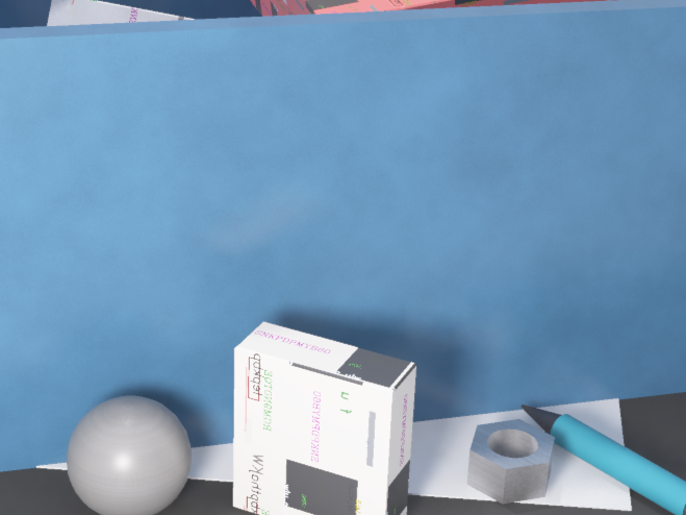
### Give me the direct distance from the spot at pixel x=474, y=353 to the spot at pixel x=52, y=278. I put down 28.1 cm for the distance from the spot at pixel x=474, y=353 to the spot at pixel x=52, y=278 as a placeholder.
Around 21.8 cm

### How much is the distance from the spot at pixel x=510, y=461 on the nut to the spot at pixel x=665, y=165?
Around 16.7 cm

